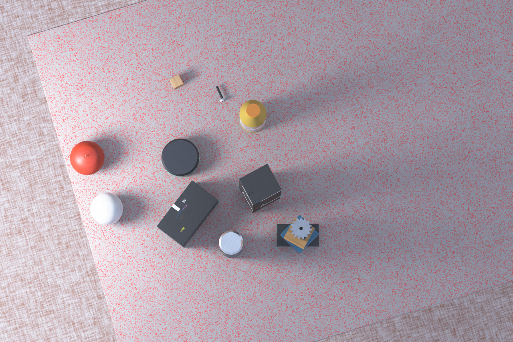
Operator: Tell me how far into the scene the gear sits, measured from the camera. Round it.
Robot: approximately 4.1 metres
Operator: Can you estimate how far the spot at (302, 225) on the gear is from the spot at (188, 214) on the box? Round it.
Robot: approximately 0.3 metres
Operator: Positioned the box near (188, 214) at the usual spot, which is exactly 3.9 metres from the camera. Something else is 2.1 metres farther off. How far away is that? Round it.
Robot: 6 metres
